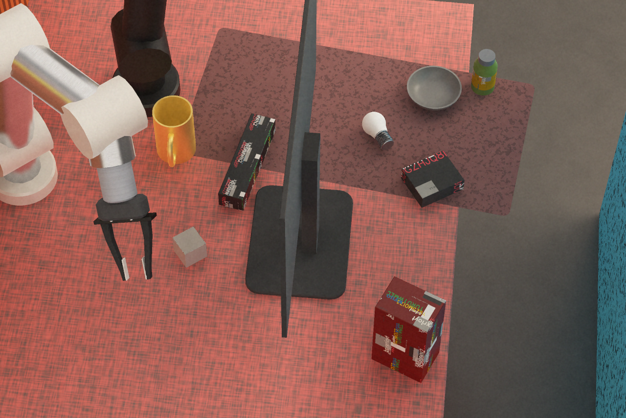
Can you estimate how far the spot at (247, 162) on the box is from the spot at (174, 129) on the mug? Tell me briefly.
About 0.5 feet, straight-line.

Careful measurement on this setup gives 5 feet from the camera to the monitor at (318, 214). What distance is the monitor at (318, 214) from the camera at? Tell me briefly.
5 feet.

